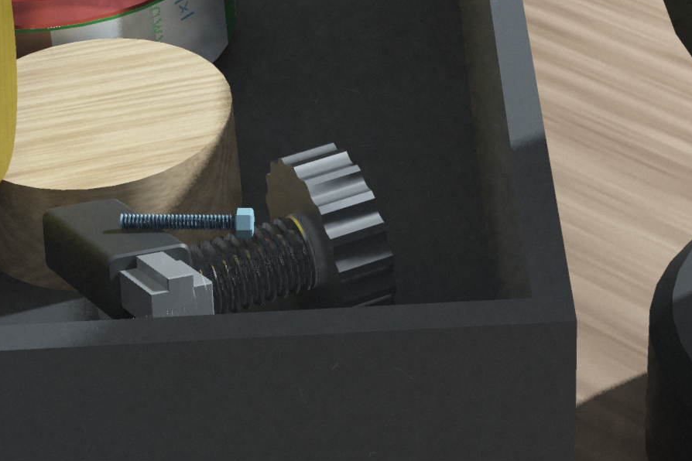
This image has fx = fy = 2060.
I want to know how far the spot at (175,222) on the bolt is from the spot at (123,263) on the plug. 0.6 inches
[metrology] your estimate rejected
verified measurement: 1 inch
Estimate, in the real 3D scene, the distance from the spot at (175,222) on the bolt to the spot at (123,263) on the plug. 1 inch
